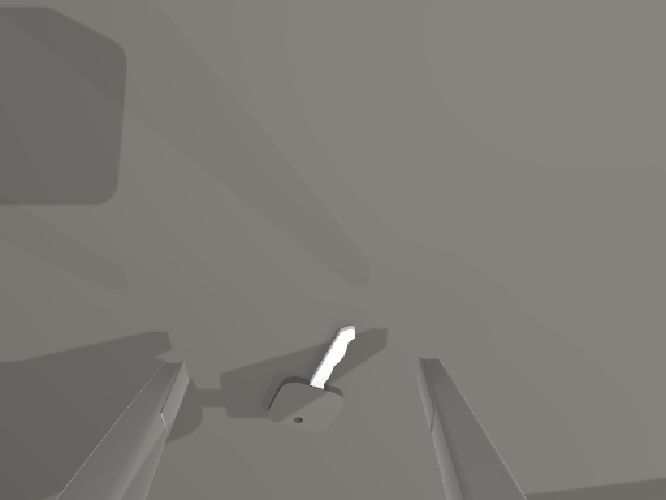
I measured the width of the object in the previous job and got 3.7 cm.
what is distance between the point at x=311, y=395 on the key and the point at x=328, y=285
5.3 cm
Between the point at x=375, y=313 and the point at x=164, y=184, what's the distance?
8.1 cm
